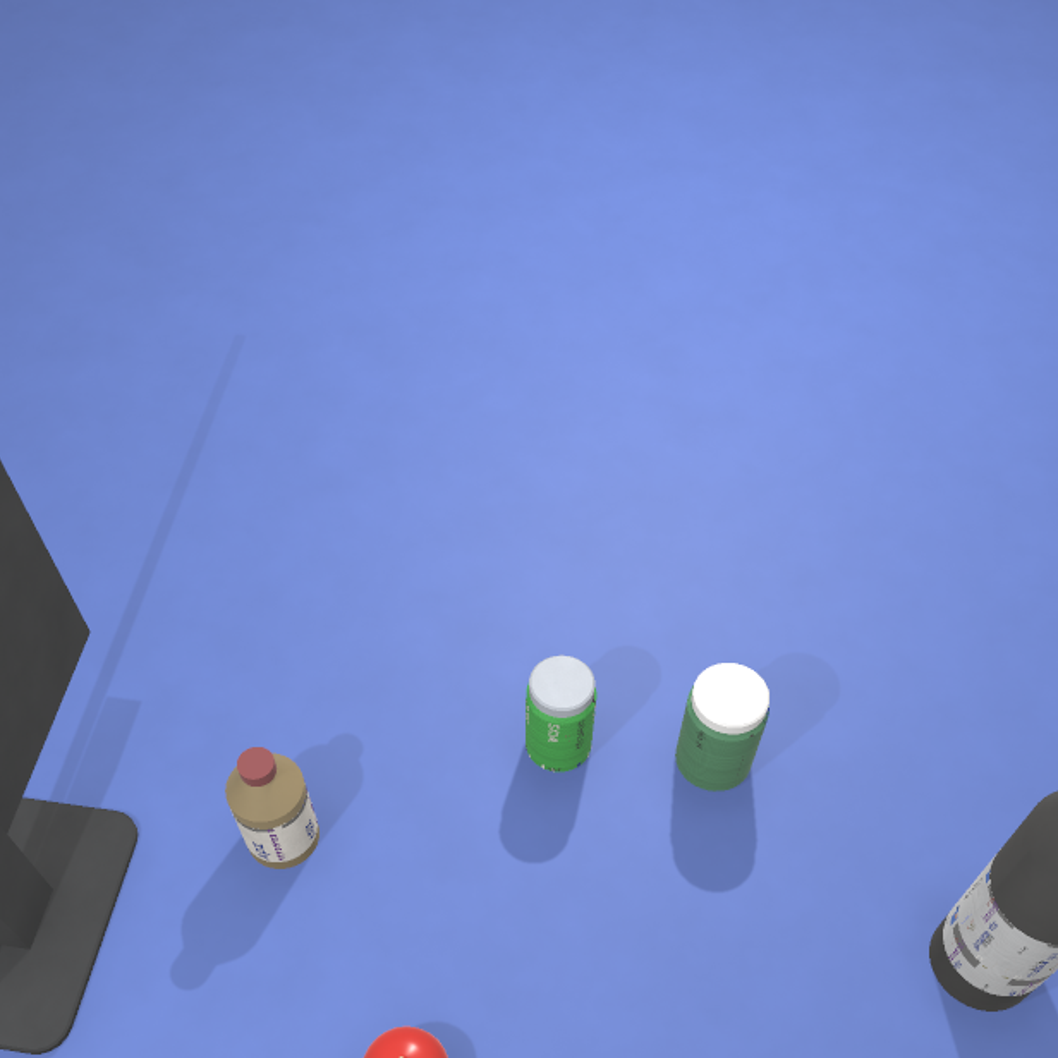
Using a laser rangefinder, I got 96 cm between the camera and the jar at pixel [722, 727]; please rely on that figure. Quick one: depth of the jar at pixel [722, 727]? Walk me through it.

Depth = 96.0 cm (as stated)
So the depth is 96.0 cm.
